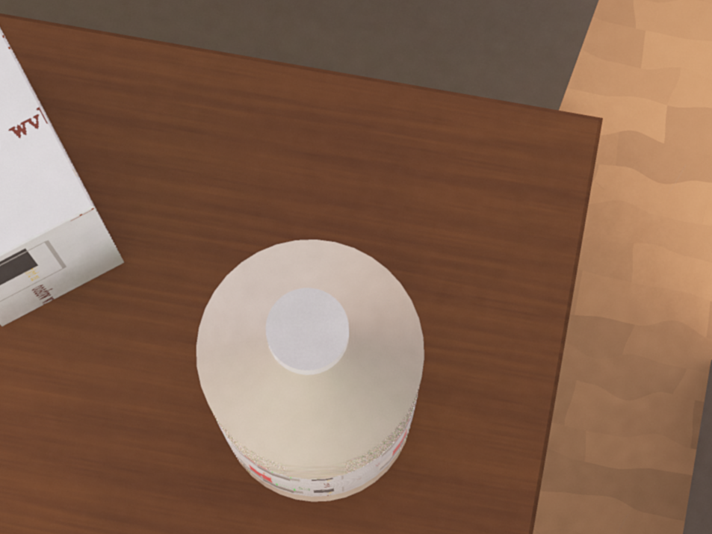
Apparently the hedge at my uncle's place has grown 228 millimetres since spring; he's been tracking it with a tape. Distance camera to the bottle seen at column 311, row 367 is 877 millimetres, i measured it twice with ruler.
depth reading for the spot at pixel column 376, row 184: 1136 millimetres
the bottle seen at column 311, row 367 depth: 877 millimetres
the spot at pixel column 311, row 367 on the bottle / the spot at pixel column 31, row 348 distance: 273 millimetres
